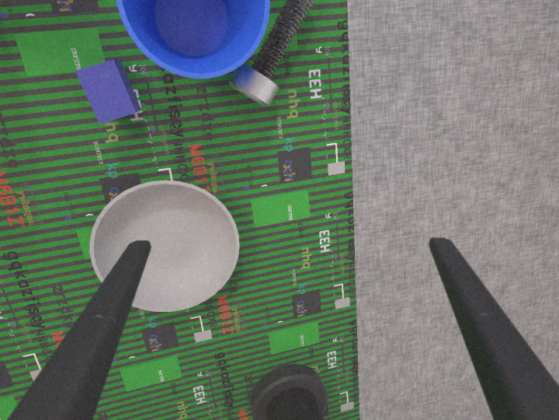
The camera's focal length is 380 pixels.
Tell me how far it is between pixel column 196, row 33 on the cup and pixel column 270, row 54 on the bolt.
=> About 2.4 inches
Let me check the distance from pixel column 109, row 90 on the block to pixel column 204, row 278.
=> About 7.1 inches
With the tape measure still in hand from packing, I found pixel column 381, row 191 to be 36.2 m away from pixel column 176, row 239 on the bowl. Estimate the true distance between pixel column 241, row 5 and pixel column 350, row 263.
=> About 10.6 inches
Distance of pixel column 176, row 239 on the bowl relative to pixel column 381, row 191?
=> That 36.2 m doesn't fit this picture. I'd estimate 36.2 inches.
